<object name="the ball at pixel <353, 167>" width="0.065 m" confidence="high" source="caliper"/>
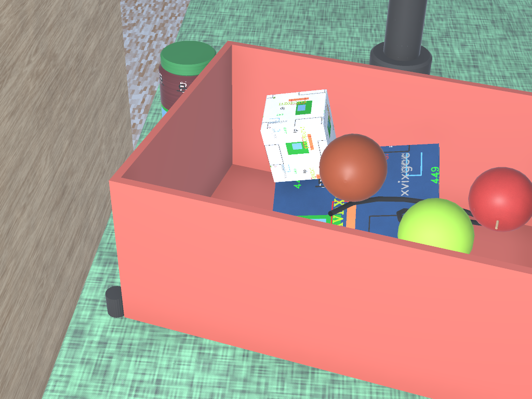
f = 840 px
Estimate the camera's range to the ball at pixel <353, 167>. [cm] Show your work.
Real size = 6.5 cm (given)
Endpoints: (322, 152), (383, 182)
Size in pixels = sqrt((383 - 322)^2 + (182 - 152)^2) = 68 px
Depth = focal length * real size / size in pixels = 840 * 6.5 / 68 = 80.3 cm
